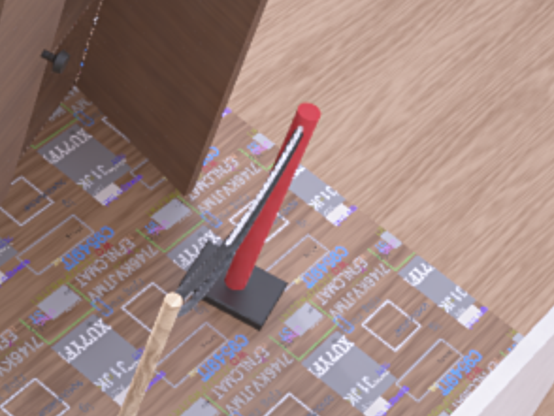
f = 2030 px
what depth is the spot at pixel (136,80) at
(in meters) 2.51
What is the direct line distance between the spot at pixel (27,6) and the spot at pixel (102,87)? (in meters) 0.52
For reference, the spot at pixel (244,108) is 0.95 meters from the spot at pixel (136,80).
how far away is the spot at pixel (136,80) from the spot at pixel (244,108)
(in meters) 0.95
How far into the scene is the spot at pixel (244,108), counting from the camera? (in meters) 3.23
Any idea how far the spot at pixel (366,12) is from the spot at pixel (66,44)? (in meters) 1.21
